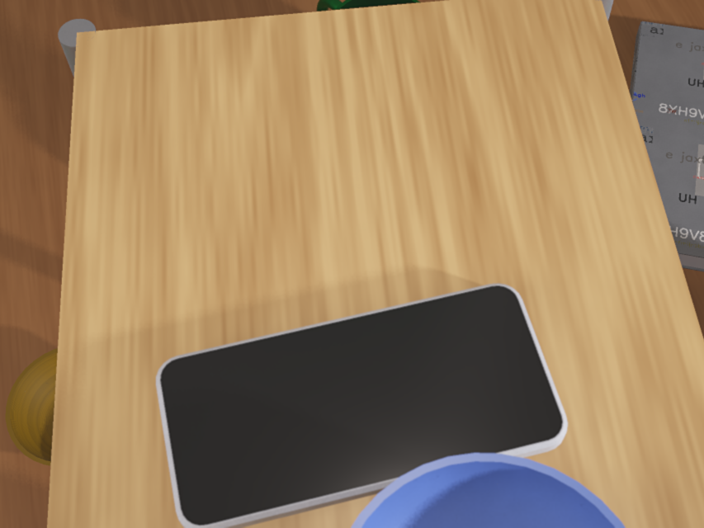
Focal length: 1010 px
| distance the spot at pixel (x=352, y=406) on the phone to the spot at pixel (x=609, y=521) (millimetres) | 103 |
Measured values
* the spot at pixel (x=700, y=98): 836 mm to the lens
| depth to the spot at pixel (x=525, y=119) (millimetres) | 465 |
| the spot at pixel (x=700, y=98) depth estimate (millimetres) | 836 |
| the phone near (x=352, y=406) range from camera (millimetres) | 387 |
